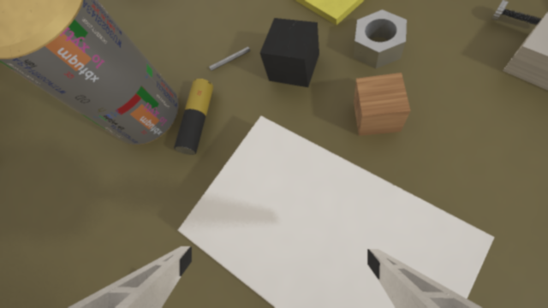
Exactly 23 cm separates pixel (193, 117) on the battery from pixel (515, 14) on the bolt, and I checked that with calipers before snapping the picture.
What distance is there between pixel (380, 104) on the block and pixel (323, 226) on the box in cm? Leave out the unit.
7.8
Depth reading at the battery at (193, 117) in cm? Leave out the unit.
20.8
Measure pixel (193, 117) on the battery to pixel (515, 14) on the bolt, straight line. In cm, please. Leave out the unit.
23
